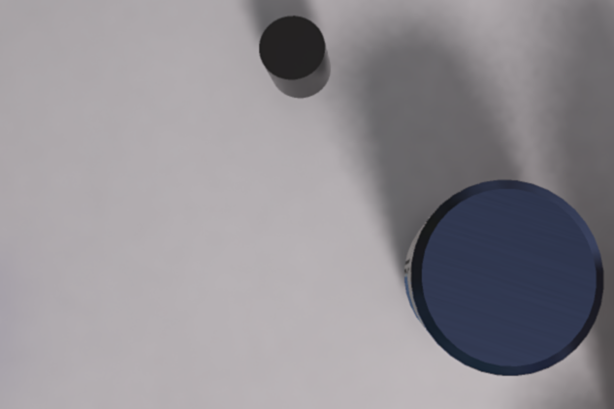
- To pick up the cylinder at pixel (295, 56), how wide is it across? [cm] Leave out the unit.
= 3
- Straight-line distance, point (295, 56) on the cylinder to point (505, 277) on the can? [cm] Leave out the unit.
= 15.4
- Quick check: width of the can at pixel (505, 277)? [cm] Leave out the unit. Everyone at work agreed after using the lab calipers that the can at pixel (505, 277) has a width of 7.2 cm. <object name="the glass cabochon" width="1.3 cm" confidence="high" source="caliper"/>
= 7.2
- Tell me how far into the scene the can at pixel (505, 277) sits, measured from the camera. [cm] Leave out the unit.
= 30.7
